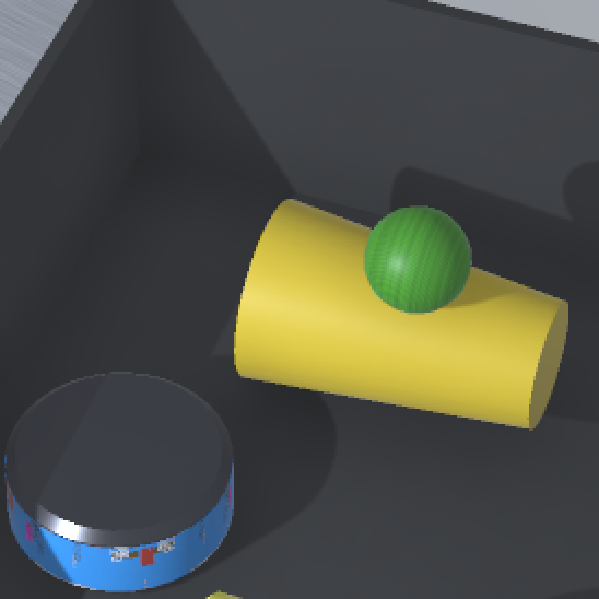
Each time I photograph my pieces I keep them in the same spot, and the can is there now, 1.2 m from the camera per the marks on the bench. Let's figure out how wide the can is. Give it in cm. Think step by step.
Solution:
Depth: about 120.0 cm (given)
Opposite edges: (7, 482), (232, 482)
Apparent size = 232 - 7 = 225 px
Focal length: about 3390 px
Real size = depth * apparent size / focal length = 120.0 * 225 / 3390 = 8.0 cm
